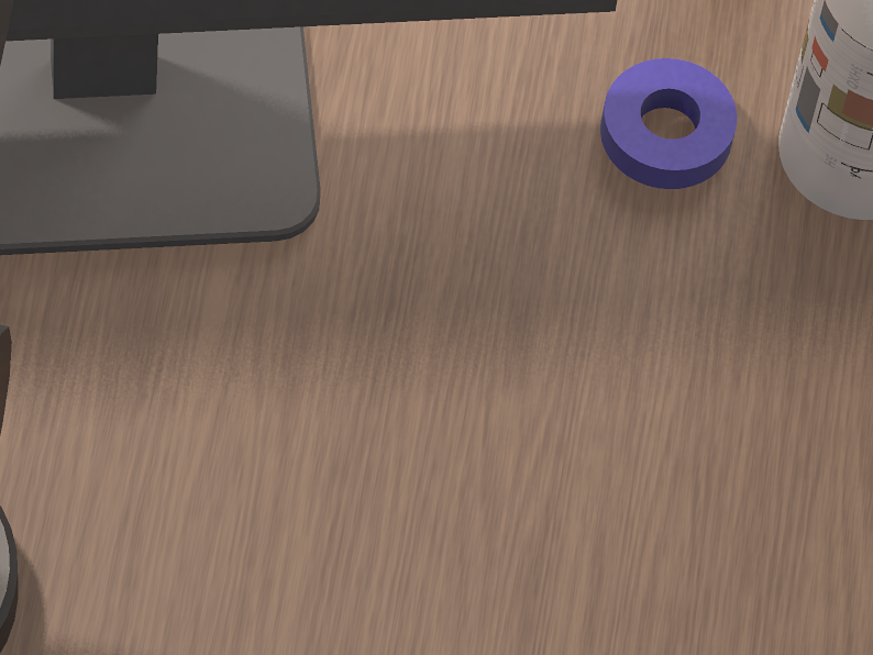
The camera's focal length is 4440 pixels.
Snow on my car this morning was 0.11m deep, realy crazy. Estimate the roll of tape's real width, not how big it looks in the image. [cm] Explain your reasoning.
Distance ≈ 235.8 cm
Endpoints: (604, 108), (732, 138)
Size in the image = √((732 − 604)² + (138 − 108)²) = 131 px
True size = distance × size in the image / focal length = 235.8 × 131 / 4440 = 7.0 cm
